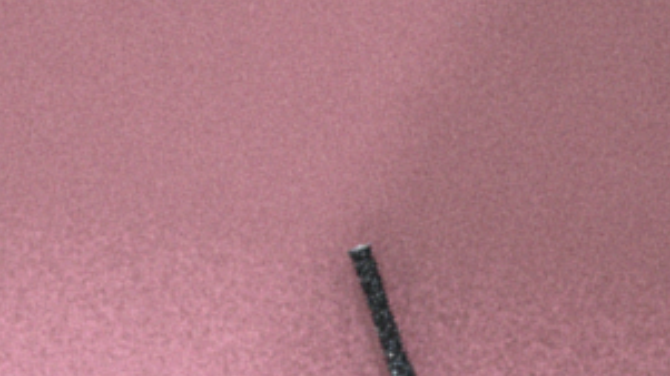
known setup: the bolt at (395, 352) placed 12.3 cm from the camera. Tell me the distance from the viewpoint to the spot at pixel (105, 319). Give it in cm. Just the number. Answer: 13.5
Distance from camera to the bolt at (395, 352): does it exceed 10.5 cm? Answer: Yes
